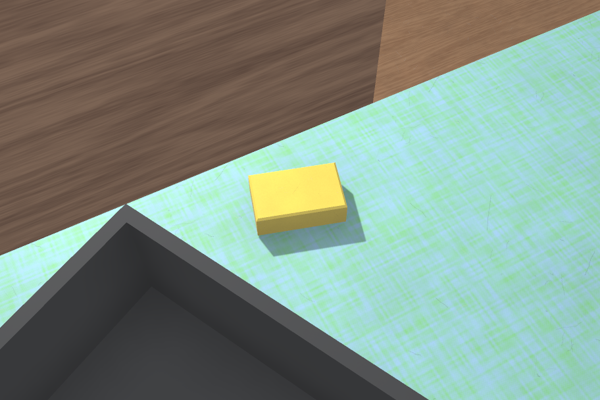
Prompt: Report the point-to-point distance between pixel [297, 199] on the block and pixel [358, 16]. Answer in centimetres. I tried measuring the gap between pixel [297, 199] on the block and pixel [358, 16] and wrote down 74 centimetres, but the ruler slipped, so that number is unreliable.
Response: That's roughly 53.6 centimetres.

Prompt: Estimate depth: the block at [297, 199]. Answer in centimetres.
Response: Estimated at 43.2 centimetres.

